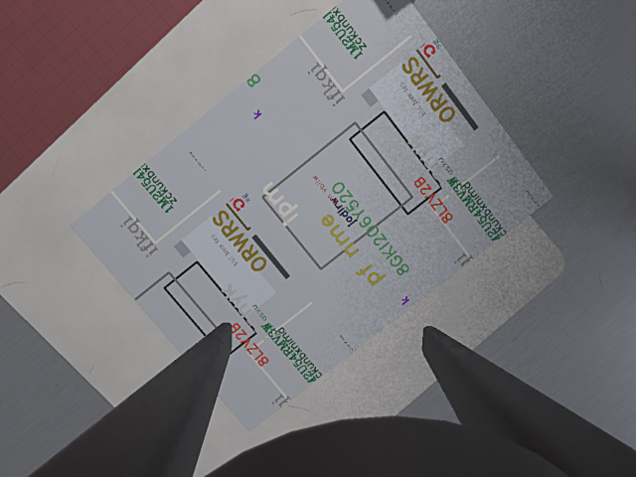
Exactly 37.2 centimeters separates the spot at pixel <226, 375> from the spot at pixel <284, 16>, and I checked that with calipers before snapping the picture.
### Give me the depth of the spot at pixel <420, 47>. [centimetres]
57.4 centimeters.

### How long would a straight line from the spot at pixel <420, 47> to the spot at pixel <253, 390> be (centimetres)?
39.3 centimeters.

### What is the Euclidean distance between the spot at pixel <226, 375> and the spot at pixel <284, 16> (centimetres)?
37.2 centimeters.

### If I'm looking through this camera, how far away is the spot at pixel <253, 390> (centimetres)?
61.9 centimeters.

